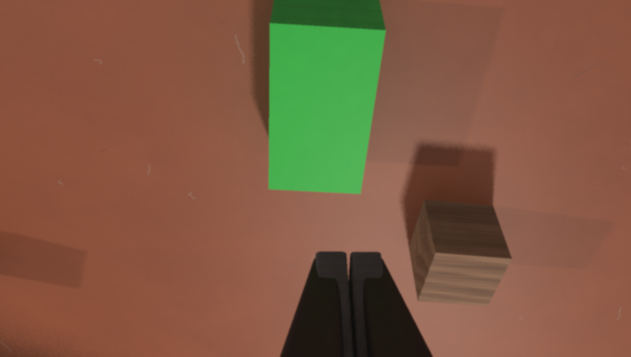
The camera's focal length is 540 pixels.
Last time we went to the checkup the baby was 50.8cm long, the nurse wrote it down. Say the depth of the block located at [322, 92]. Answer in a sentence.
Seen from the camera, the block located at [322, 92] lies at a depth of 23.3cm.
